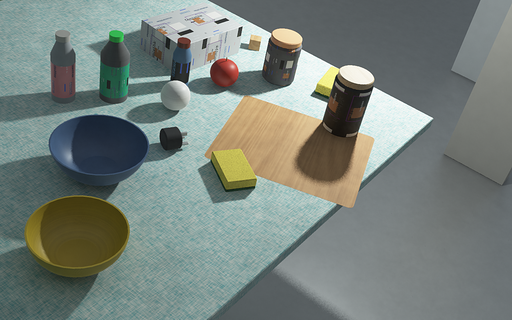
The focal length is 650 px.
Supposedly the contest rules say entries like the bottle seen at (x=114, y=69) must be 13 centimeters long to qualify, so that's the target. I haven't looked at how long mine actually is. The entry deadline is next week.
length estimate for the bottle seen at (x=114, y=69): 17 centimeters
